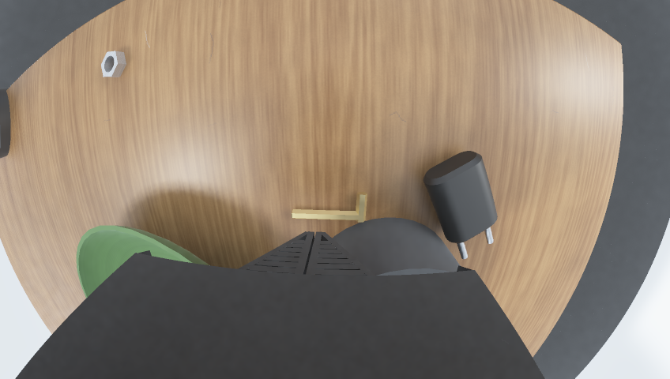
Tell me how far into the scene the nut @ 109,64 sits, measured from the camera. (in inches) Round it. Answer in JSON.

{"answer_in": 4}

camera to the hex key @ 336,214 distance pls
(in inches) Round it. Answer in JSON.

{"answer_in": 5}

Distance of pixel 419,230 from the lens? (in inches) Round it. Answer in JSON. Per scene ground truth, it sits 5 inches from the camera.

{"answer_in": 5}

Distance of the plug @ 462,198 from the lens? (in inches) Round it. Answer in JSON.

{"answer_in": 4}

